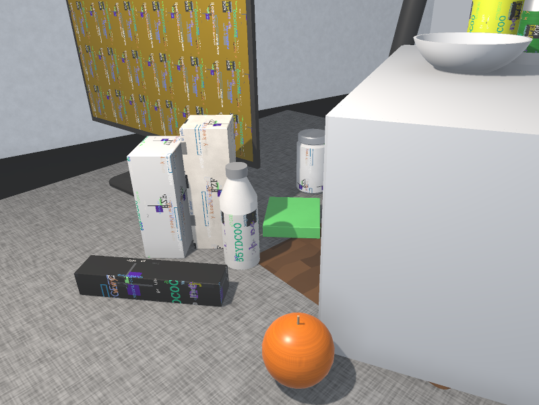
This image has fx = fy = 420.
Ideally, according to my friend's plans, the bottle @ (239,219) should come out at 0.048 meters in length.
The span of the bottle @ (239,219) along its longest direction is 0.159 meters.
